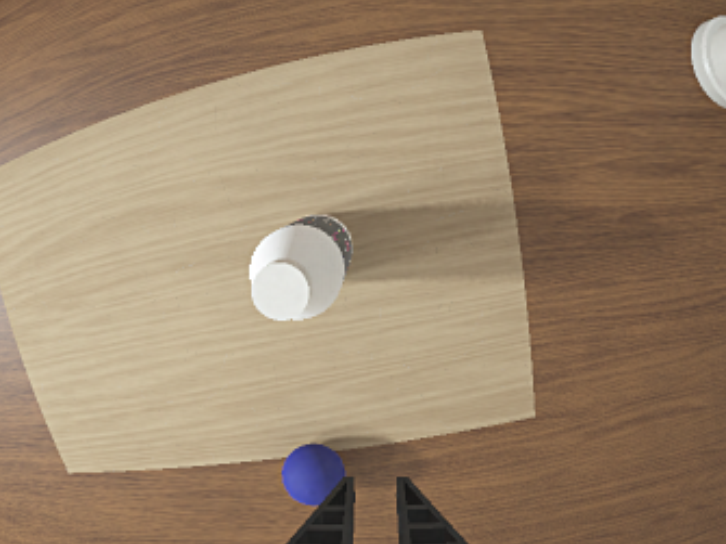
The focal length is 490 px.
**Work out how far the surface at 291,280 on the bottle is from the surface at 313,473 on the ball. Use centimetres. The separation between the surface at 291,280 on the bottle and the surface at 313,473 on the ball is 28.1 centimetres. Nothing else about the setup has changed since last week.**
28.1 centimetres.

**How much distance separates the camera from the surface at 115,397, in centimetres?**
56.7 centimetres.

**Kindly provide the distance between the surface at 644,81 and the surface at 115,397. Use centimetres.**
76.1 centimetres.

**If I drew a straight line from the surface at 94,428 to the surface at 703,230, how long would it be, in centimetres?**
84 centimetres.

